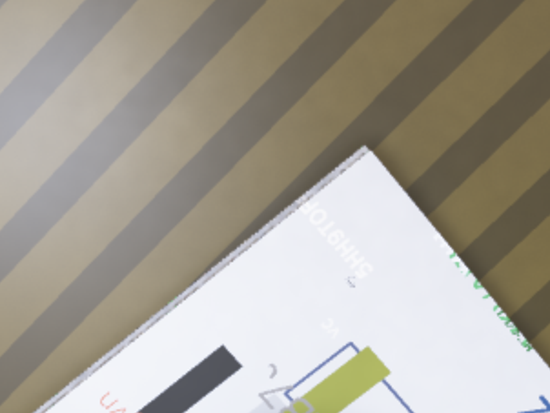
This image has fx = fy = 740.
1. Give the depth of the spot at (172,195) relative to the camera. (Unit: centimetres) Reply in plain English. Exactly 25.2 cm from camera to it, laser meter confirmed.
It's 25.2 cm, as stated.
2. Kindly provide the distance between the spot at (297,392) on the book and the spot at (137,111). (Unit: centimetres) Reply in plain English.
Straight line: 11.2 cm.
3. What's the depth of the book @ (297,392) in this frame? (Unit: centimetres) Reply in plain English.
The depth is 26.6 cm.
